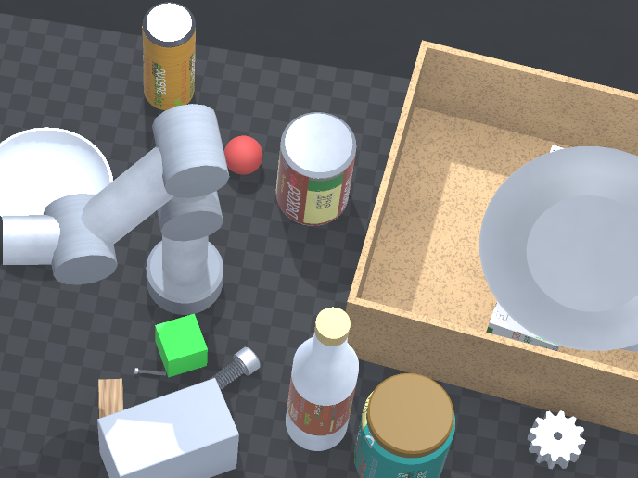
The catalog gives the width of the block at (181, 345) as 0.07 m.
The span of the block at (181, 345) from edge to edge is 0.07 m.
